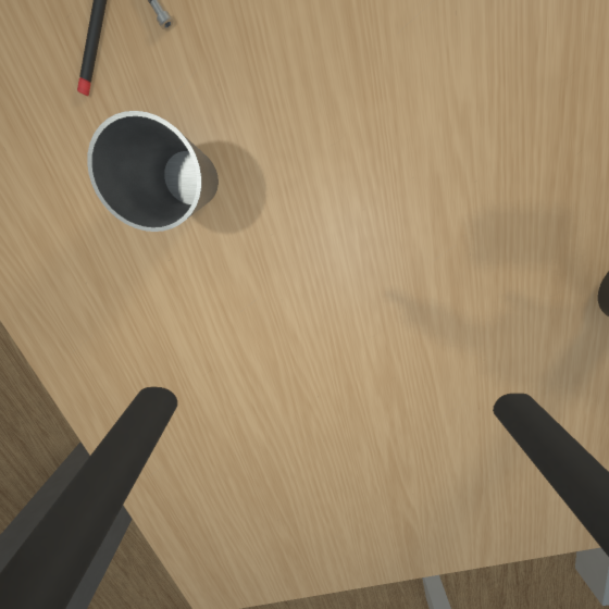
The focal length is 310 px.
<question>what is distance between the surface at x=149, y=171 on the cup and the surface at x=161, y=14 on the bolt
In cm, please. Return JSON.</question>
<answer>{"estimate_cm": 12.7}</answer>
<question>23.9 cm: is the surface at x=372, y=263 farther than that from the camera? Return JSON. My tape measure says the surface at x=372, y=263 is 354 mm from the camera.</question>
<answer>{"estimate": true}</answer>
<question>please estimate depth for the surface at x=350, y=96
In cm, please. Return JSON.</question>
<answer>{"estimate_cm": 29.5}</answer>
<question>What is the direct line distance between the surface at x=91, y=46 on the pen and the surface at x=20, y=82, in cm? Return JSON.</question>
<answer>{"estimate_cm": 8.2}</answer>
